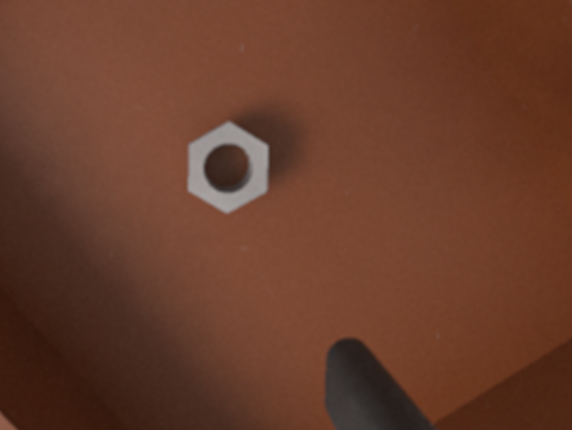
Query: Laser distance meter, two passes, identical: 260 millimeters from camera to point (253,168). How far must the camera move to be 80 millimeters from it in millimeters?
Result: 180
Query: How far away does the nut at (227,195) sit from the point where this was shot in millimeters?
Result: 260
